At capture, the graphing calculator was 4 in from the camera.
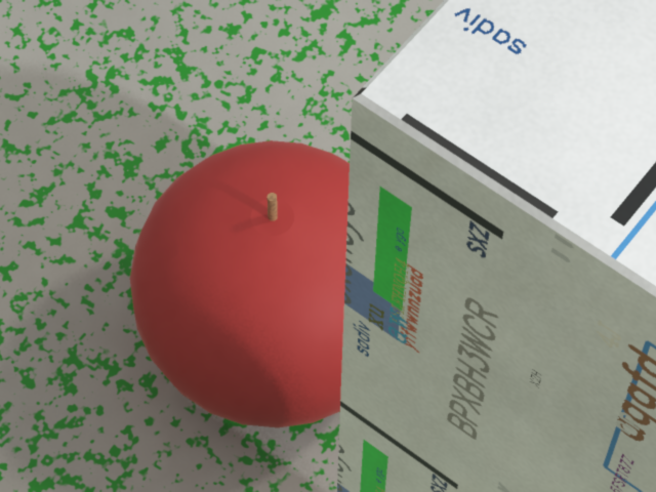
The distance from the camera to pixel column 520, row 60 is 9.4 in.
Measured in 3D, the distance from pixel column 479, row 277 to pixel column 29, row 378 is 13 in.
